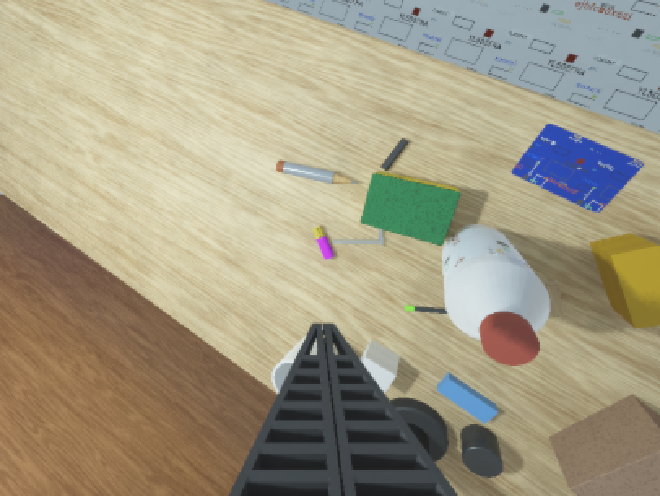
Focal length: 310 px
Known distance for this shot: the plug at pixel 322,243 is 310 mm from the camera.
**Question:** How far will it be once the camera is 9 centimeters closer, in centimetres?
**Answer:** 22 centimeters

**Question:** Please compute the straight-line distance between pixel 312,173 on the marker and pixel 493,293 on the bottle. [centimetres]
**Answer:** 18.2 centimeters

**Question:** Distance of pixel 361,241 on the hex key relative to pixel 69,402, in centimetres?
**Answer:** 43.1 centimeters

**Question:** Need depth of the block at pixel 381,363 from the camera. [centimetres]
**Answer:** 30.8 centimeters

